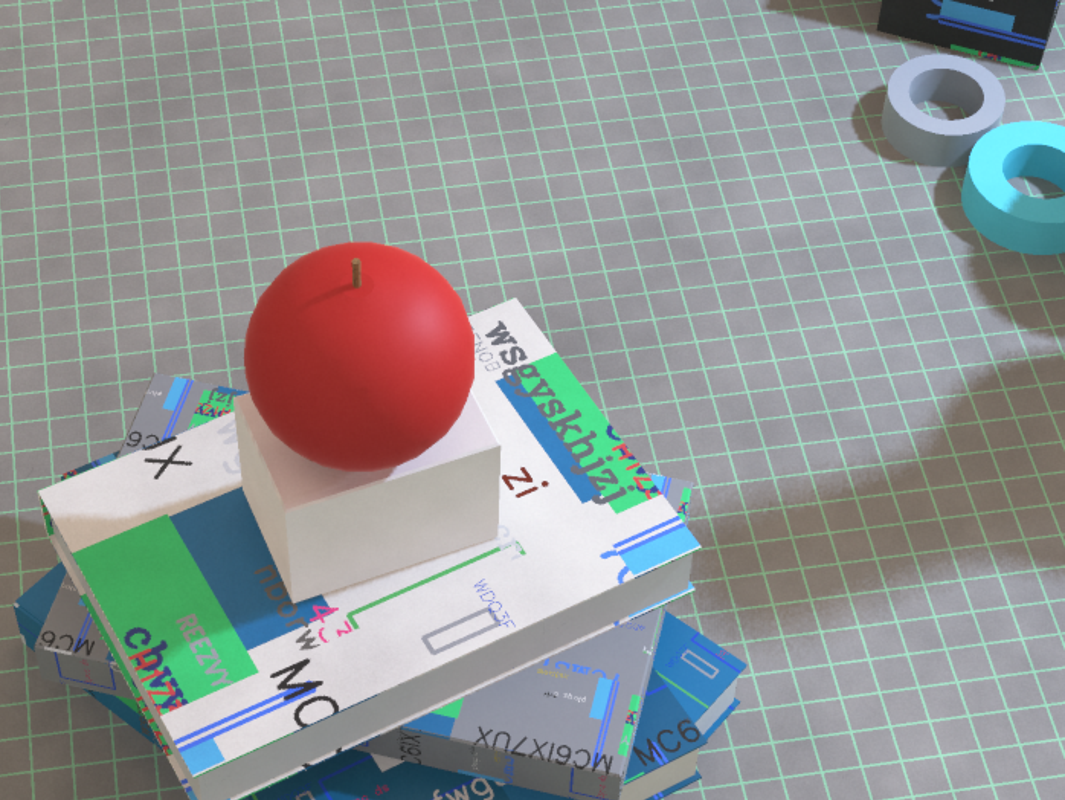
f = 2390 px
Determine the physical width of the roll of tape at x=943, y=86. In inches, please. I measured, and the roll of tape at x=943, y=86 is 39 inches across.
39 inches can't be right. It looks like about 1.9 inches.
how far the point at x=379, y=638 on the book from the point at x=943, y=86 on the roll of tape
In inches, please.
Approximately 16.8 inches
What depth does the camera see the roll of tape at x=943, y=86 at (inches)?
Approximately 40.9 inches
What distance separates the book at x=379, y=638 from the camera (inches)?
Approximately 29.8 inches
